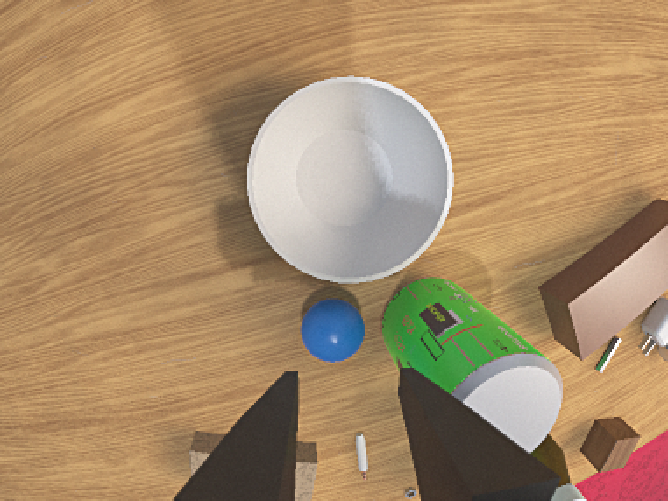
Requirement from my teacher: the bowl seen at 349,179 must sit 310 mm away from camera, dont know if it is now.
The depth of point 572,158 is 258 mm.
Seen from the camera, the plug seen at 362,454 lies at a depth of 286 mm.
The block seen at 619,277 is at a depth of 240 mm.
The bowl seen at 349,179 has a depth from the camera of 243 mm.
